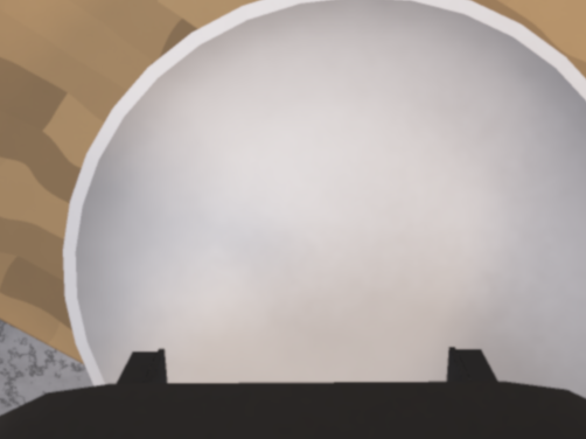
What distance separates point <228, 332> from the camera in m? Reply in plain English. The depth of point <228, 332> is 0.178 m.
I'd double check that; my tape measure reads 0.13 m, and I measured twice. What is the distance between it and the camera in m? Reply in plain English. Measured from the camera, point <228, 332> is 0.13 m away.
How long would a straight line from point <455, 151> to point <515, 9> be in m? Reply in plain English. The 3D distance between point <455, 151> and point <515, 9> comes to 0.03 m.
